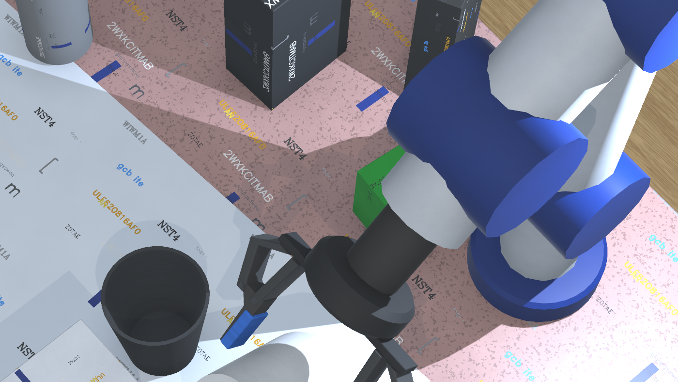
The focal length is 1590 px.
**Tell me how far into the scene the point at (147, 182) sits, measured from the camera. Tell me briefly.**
About 141 centimetres from the camera.

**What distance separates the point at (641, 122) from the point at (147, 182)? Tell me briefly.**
About 119 centimetres apart.

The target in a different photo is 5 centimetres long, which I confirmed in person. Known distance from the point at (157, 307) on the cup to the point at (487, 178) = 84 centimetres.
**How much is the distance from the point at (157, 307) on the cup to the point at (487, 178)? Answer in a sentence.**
I'll go with the given 84 centimetres.

